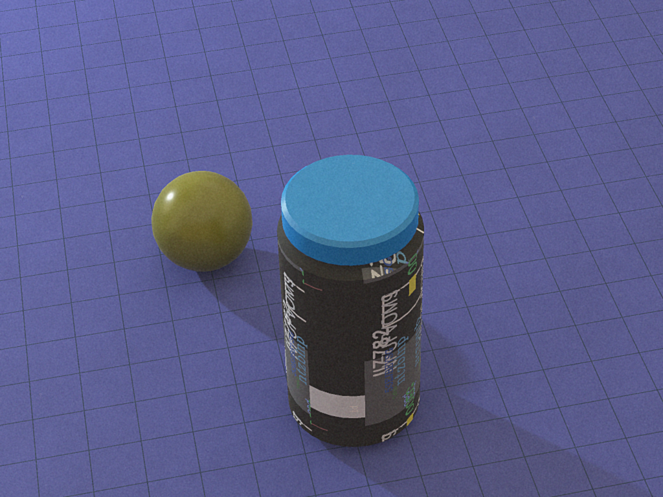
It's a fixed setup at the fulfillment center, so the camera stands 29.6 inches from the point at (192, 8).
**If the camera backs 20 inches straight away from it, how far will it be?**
49.6 inches

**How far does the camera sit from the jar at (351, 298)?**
19.3 inches

